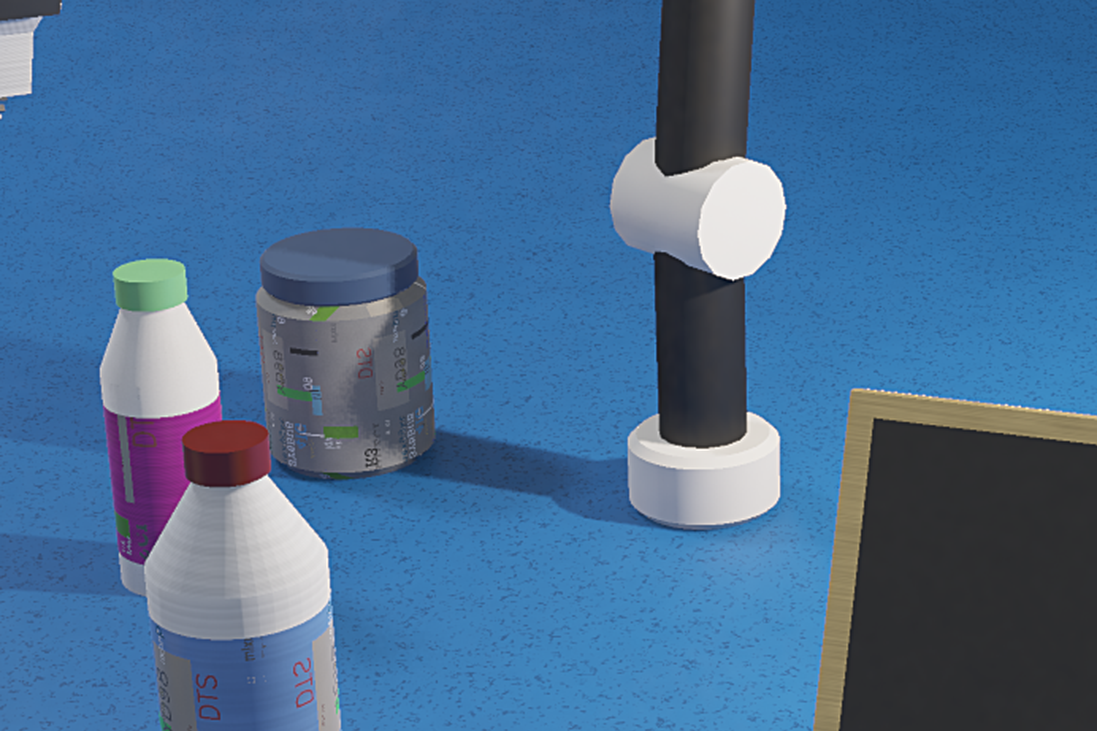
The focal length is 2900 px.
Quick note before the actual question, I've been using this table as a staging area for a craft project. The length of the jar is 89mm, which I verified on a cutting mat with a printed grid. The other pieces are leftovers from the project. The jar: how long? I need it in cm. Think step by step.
Physical span: about 8.9 cm (from the question)
No estimate is needed, so the answer is 8.9 cm.
